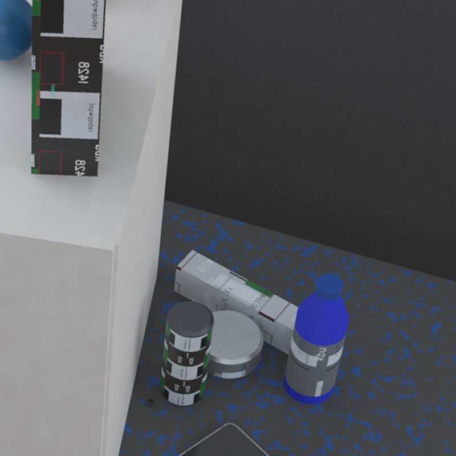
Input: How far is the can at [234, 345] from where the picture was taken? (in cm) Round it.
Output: 188 cm.
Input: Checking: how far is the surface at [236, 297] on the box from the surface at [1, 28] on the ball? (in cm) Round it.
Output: 56 cm.
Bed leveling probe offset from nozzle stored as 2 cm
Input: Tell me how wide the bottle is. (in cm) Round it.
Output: 6 cm.
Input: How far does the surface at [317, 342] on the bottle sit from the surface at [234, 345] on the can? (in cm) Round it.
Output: 13 cm.
